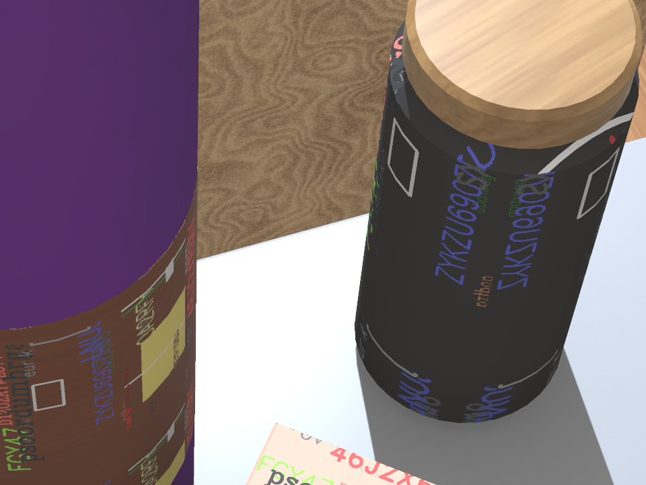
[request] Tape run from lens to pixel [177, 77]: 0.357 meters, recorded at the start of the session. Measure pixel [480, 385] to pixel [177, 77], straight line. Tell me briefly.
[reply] Straight line: 0.175 meters.
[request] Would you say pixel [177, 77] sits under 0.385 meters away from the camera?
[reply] Yes
